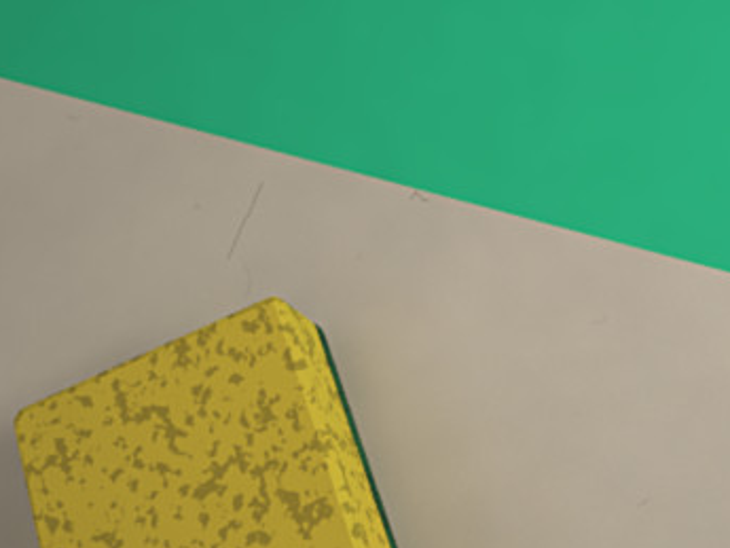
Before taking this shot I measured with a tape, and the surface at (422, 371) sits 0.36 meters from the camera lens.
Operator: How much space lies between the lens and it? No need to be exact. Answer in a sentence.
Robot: It's 0.36 meters, as stated.
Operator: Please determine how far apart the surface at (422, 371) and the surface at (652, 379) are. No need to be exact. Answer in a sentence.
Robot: It comes to 0.08 meters.
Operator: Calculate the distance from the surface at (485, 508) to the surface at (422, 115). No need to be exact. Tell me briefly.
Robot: Straight line: 0.14 meters.
